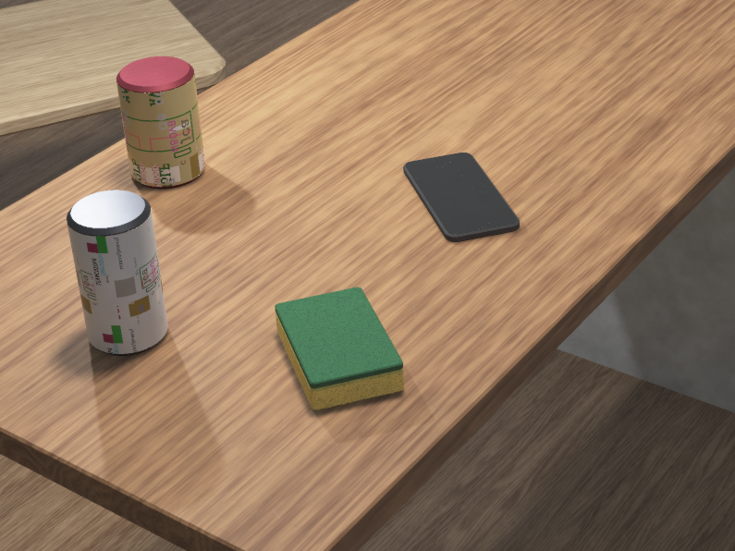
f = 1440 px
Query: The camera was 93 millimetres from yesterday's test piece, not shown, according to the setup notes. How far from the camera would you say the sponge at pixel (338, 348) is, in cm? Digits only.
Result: 111.9
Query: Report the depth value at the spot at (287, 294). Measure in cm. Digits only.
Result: 123.3
